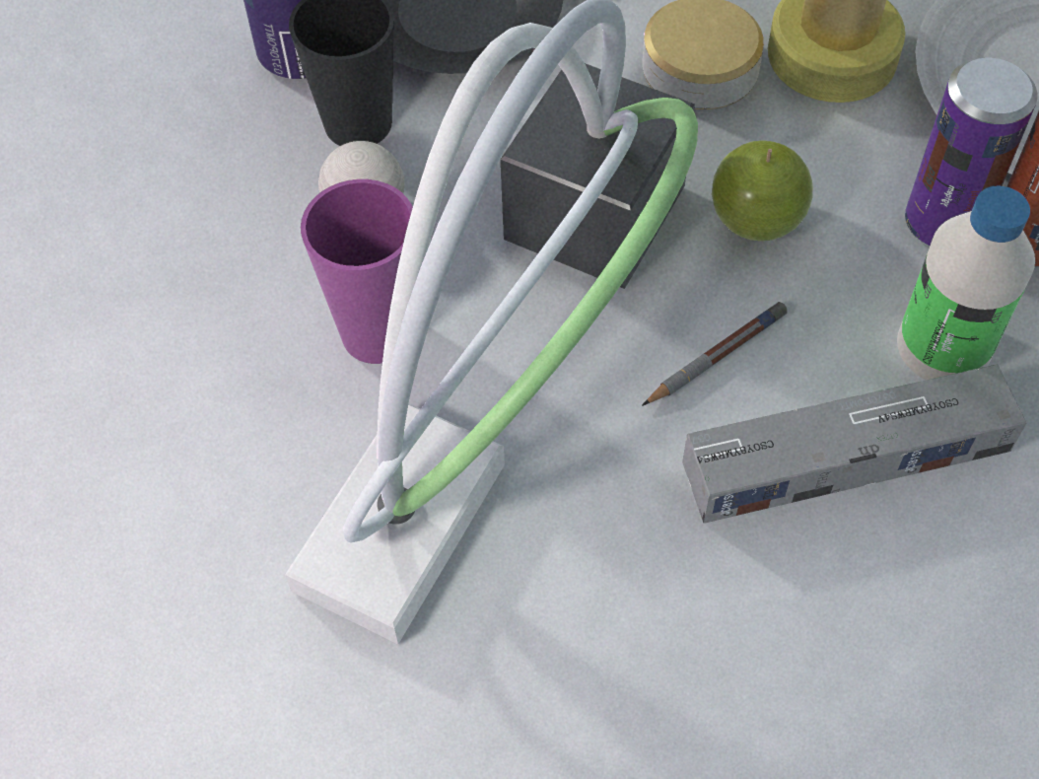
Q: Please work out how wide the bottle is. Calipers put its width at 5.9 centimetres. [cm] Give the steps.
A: Physical span: about 5.9 cm, as given
Answer: 5.9 cm
